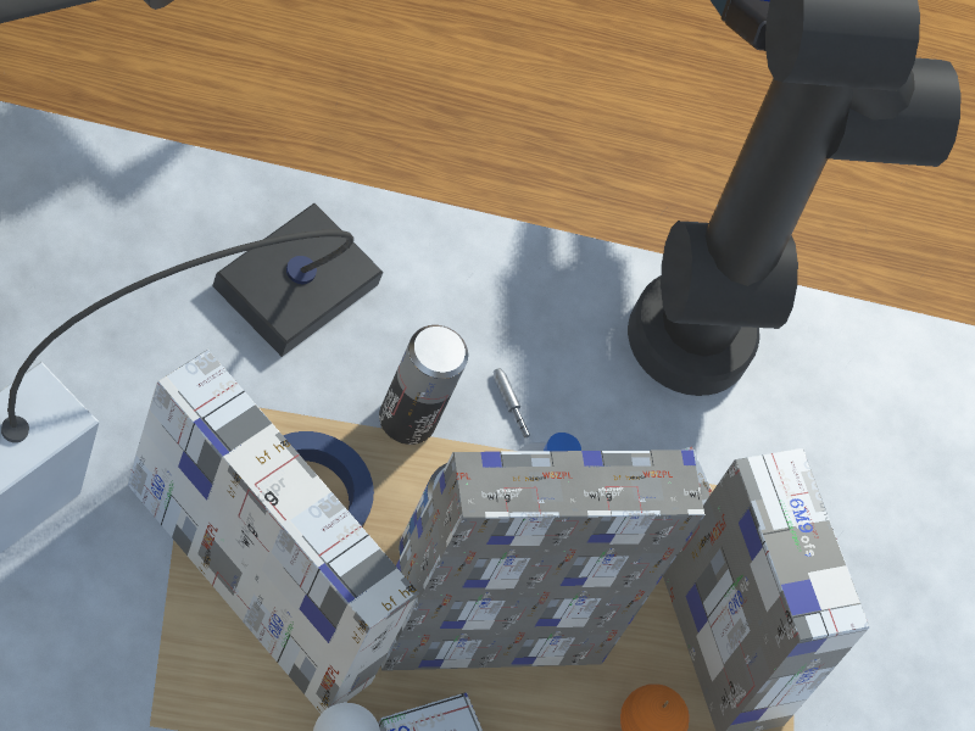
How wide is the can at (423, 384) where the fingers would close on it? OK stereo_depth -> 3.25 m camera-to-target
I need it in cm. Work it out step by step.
Depth ≈ 325.0 cm (from the question)
Endpoints: (396, 372), (450, 397)
Span in the image = √((450 − 396)² + (397 − 372)²) = 60 px
Focal length ≈ 2880 px
Physical span = depth × span in the image / focal length = 325.0 × 60 / 2880 = 6.8 cm
